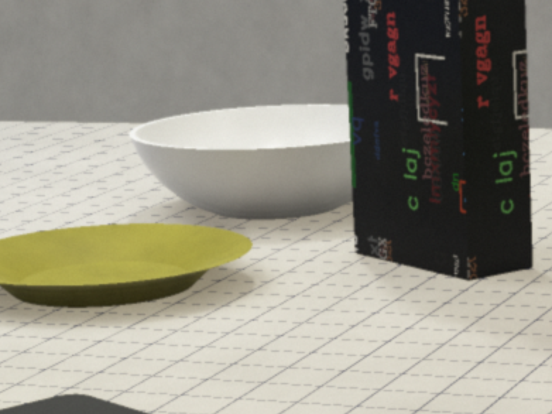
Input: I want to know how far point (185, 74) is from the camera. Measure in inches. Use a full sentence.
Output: The camera is separated from point (185, 74) by 181.4 inches.
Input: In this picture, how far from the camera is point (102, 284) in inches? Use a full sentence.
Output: In camera coordinates, point (102, 284) has a depth of 40.7 inches.
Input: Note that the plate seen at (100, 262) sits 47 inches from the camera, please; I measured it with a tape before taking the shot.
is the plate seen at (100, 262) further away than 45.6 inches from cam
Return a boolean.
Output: true
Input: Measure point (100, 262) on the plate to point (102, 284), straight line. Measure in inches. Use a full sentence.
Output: The Euclidean distance from point (100, 262) on the plate to point (102, 284) measures 4.5 inches.
